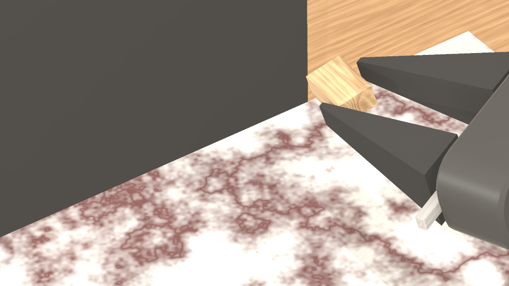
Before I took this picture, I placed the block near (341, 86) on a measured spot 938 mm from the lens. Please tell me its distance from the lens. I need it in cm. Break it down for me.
Distance from the camera: about 93.8 cm, as given
There's nothing to calculate: the depth is 93.8 cm.
